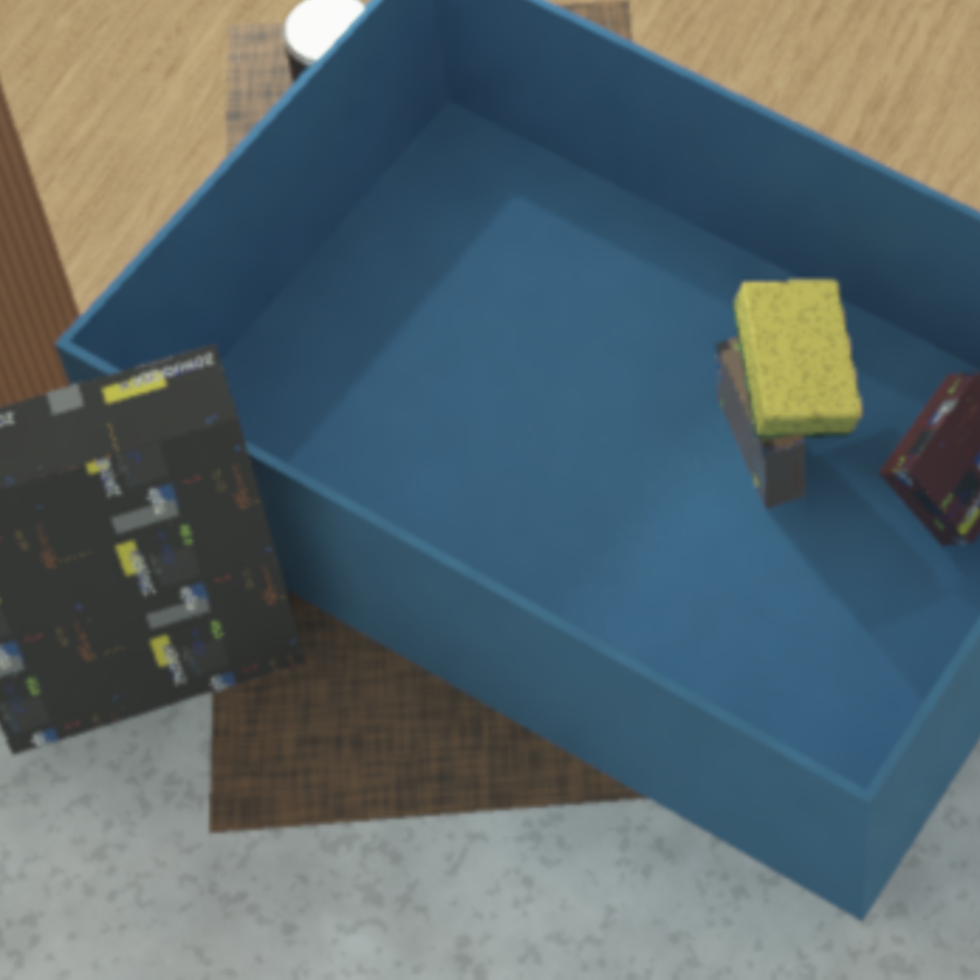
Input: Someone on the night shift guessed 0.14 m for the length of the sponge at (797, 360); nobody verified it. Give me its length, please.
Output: 0.11 m
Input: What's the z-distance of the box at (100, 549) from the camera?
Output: 1.74 m
